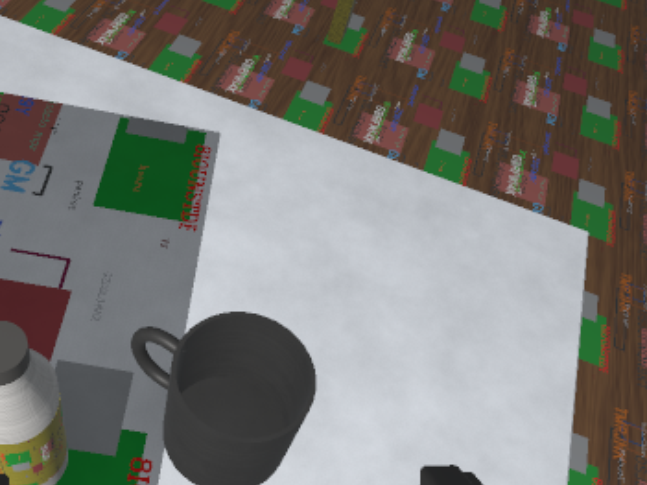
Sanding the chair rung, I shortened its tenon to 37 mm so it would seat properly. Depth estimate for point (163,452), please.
Somewhere near 447 mm.
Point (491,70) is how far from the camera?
That's 1955 mm.
